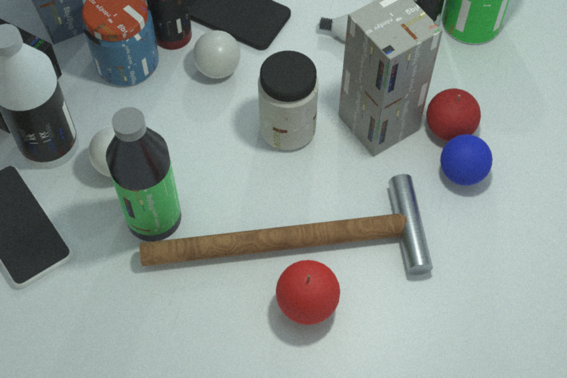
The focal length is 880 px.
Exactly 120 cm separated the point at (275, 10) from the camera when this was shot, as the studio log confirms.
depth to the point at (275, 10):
120 cm
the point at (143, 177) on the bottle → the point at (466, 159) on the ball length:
37.7 cm
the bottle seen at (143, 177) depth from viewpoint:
91 cm
